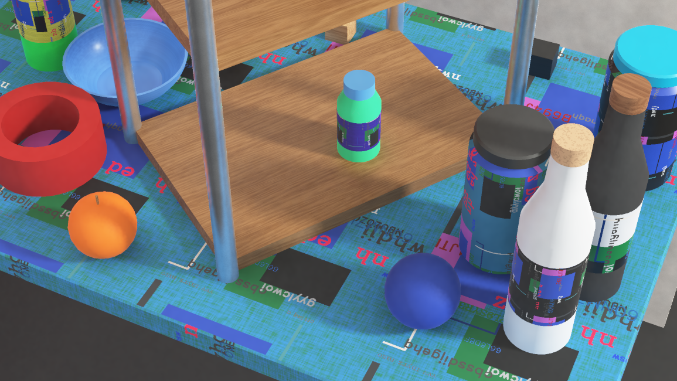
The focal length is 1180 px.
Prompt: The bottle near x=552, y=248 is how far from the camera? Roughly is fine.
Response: About 92 cm

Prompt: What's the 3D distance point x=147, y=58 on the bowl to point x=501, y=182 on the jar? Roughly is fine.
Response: About 48 cm

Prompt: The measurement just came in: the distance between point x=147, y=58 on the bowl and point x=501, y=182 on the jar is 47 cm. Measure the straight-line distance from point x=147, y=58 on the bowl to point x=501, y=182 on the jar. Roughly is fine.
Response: 47 cm

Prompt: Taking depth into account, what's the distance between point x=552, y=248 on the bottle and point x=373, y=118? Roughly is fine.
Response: About 27 cm

